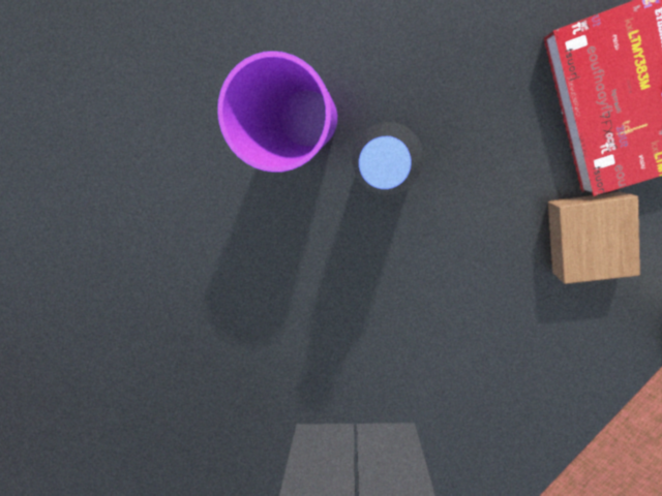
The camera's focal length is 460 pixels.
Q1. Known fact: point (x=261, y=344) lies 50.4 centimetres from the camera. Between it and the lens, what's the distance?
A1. 50.4 centimetres

